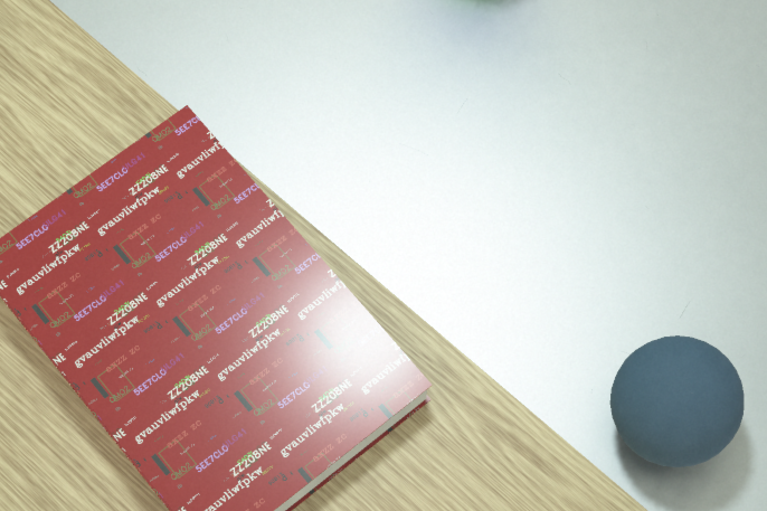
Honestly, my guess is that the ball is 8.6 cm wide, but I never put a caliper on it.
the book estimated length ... 21.2 cm
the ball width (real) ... 6.5 cm
